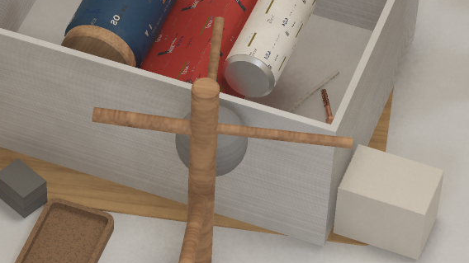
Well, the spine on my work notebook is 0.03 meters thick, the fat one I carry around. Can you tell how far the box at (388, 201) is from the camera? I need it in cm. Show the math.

True size ≈ 10.0 cm
Edges: (339, 185), (435, 216)
Size in the image = √((435 − 339)² + (216 − 185)²) = 101 px
Focal length ≈ 2250 px
Distance = focal length × true size ÷ size in the image = 2250 × 10.0 ÷ 101 = 222.8 cm
